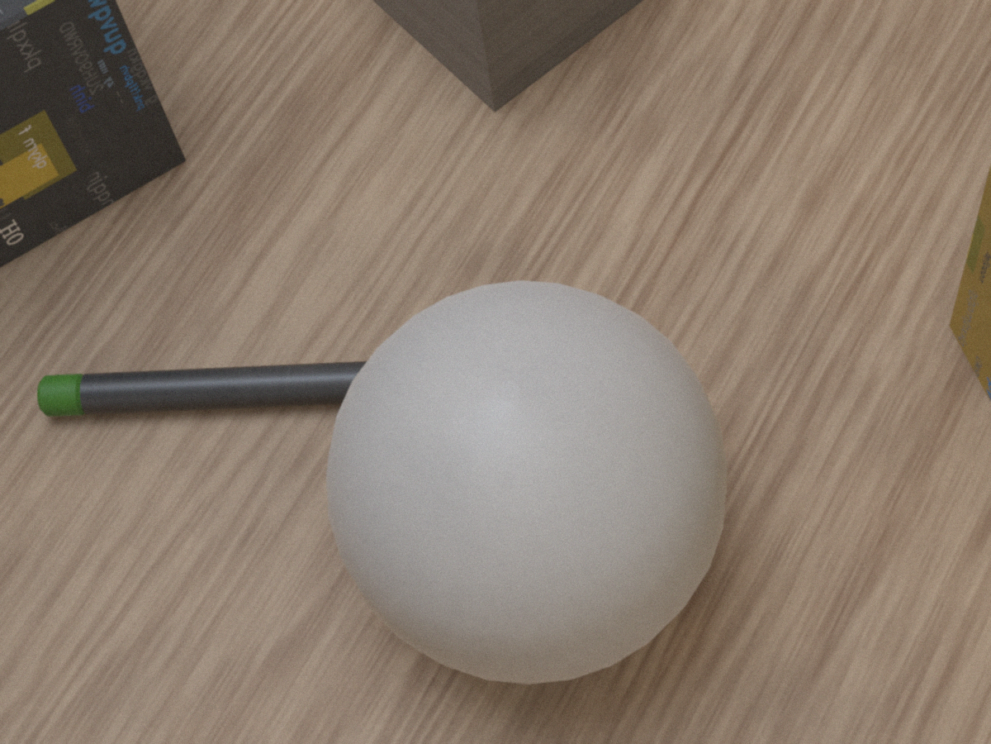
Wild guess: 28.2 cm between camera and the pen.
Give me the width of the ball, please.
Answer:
6.9 cm
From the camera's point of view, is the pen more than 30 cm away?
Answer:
Yes
